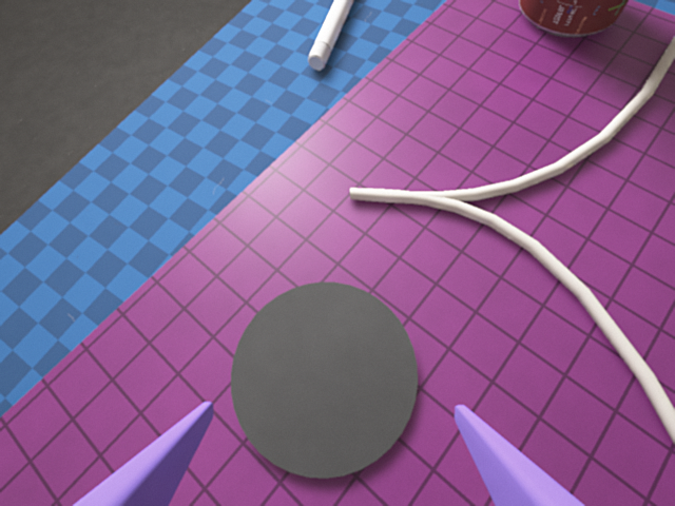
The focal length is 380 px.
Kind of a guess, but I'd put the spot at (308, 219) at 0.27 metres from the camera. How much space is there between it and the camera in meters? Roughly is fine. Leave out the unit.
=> 0.21
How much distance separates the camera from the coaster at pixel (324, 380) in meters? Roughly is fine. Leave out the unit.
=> 0.17
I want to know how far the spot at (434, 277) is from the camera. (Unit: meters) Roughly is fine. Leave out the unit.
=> 0.19
